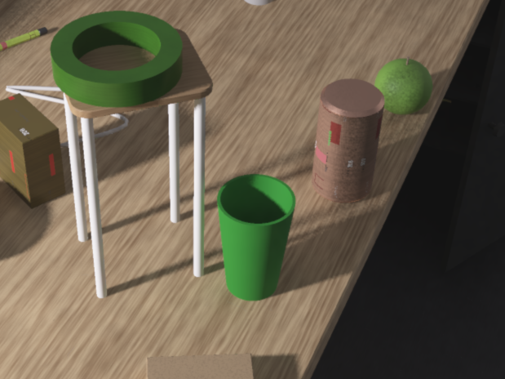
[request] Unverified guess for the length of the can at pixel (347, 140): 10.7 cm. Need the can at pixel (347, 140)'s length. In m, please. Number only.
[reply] 0.133
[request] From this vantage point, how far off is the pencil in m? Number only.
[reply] 1.347
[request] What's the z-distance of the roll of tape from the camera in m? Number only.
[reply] 0.86
